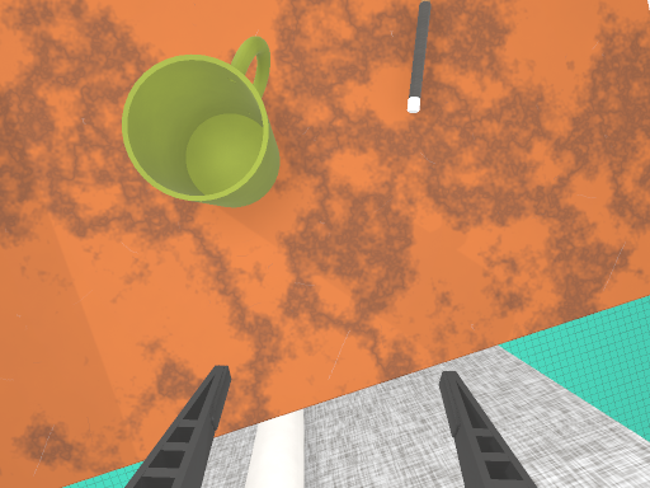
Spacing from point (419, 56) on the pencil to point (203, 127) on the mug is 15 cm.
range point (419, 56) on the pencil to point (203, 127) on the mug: 15 cm
